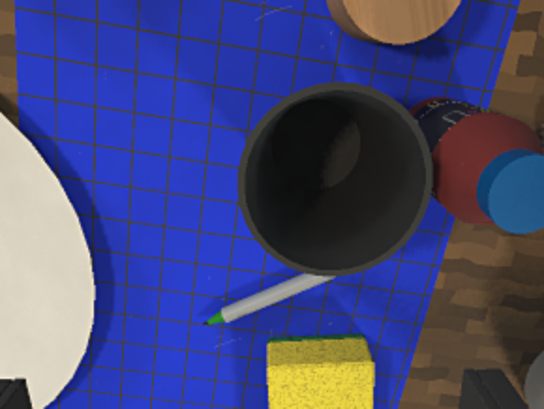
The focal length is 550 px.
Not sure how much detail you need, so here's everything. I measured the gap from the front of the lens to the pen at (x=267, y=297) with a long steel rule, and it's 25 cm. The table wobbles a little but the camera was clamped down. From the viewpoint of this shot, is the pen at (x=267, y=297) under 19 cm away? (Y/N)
N

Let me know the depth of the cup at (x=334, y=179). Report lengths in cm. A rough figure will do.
24 cm.

